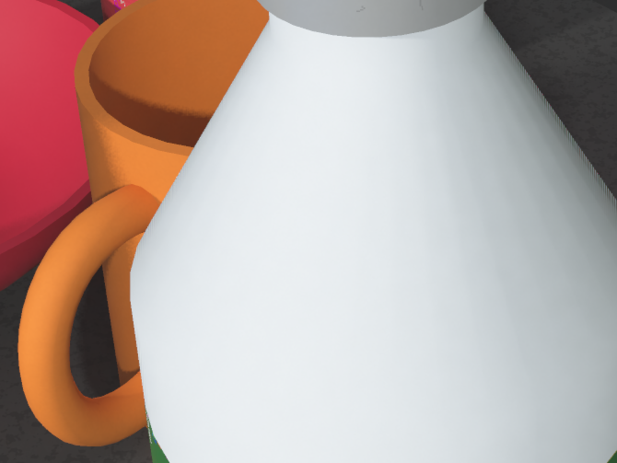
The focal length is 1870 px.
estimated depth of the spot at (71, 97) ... 489 mm
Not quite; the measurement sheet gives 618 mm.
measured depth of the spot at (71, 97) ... 618 mm
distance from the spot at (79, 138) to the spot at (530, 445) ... 341 mm
